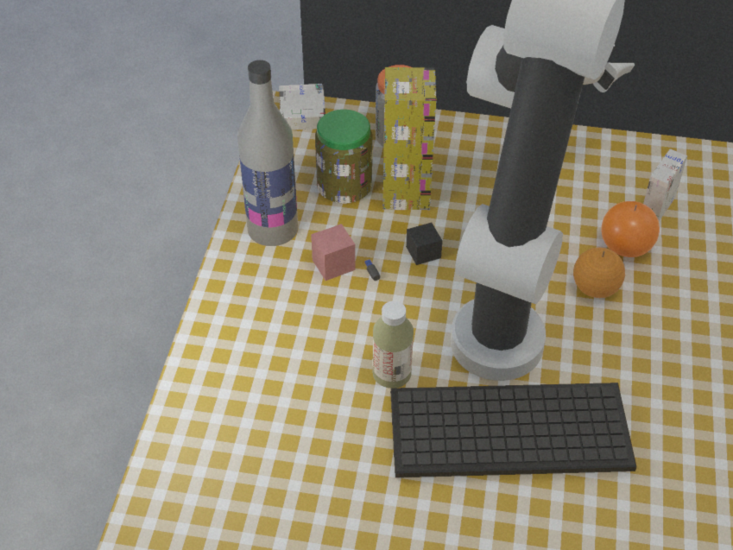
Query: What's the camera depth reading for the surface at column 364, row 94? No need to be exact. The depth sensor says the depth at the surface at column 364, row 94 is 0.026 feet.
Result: About 8 feet, going by the photo. Is 0.026 feet a typo?
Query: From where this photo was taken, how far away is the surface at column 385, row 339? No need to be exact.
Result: Approx. 5 feet.
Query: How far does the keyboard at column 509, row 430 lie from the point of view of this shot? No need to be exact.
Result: Approx. 5 feet.
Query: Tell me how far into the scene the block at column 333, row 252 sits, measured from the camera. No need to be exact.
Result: Approx. 5 feet.
